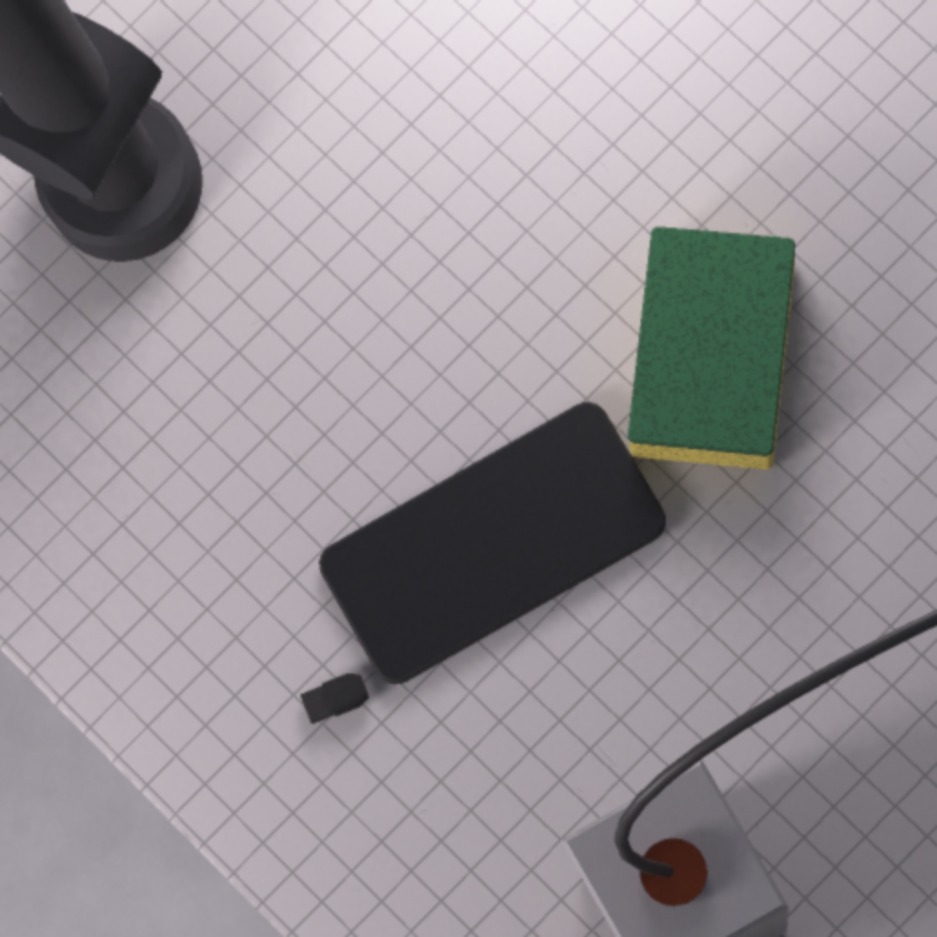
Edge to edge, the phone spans 8 centimetres.
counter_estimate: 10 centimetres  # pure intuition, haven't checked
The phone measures 8 centimetres across.
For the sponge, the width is 7 centimetres.
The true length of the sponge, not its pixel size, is 11 centimetres.
